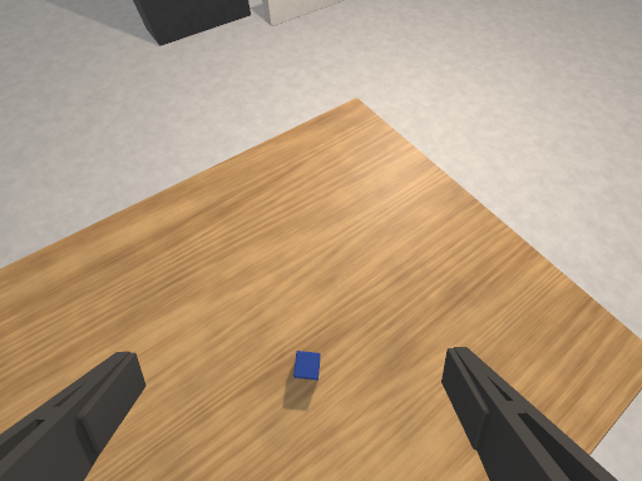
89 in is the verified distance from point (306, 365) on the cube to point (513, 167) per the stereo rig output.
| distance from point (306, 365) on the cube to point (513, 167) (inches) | 89 |
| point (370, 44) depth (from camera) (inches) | 108 |
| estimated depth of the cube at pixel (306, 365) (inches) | 14 |
